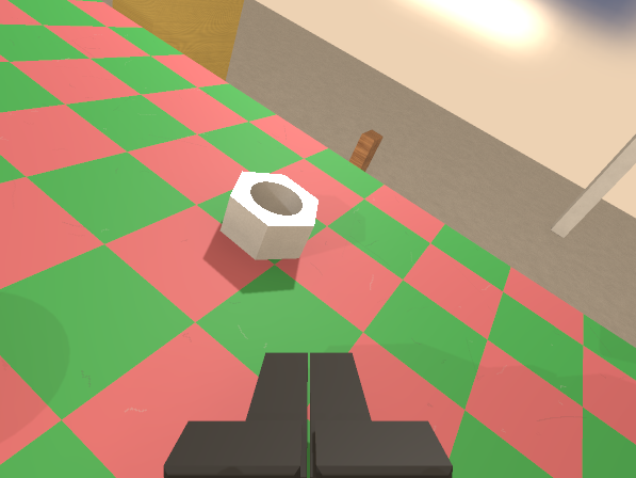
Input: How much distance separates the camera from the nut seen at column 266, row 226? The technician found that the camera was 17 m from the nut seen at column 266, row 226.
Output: Roughly 17 cm. The 17 m figure must have the wrong number or unit.
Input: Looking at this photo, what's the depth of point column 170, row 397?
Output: approximately 12.3 cm
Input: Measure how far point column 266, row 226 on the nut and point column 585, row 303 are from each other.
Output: approximately 253.1 cm
